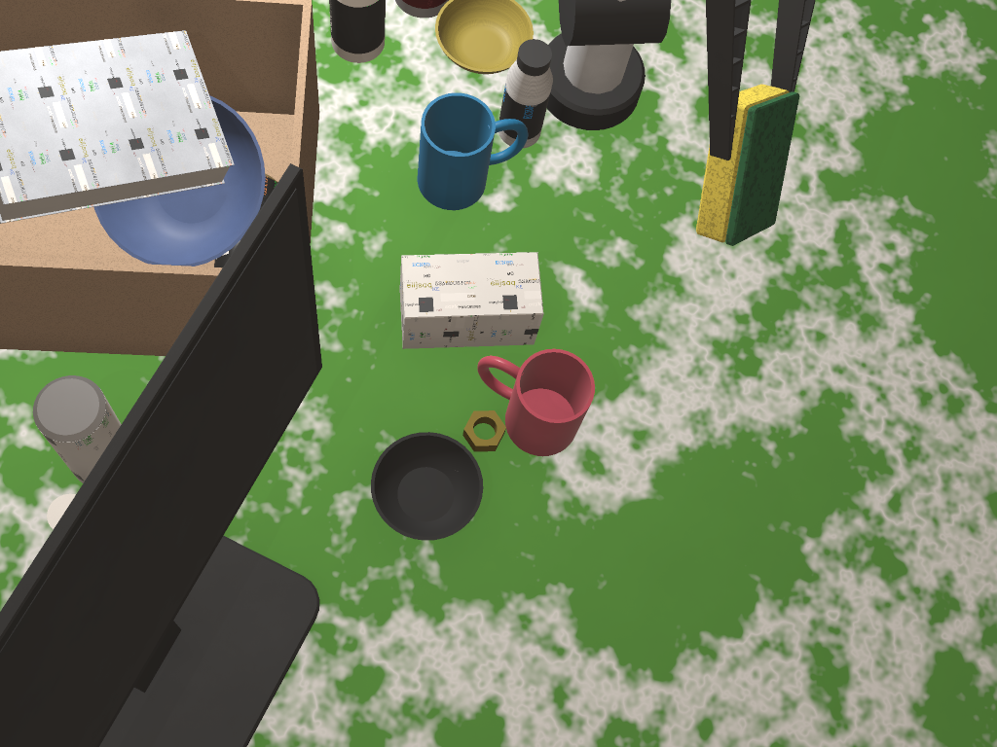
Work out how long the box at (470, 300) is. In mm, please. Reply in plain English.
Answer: Around 121 mm long.
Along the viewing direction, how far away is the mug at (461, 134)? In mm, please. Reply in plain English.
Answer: About 1156 mm from the camera.
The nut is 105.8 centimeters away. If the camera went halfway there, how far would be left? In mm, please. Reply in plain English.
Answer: That would be 529 mm.
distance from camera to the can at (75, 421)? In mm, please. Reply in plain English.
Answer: Depth: 899 mm.
